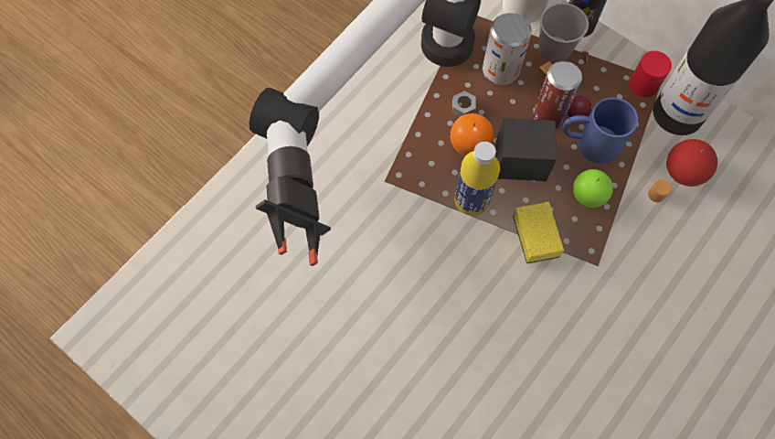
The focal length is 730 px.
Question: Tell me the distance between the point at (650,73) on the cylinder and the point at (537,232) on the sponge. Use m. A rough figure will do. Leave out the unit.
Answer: 0.34

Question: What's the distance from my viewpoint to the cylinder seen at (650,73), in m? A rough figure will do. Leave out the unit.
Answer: 1.21

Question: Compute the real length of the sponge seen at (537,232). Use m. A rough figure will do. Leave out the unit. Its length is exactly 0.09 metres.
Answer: 0.09

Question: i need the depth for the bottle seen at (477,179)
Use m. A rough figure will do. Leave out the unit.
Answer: 1.04

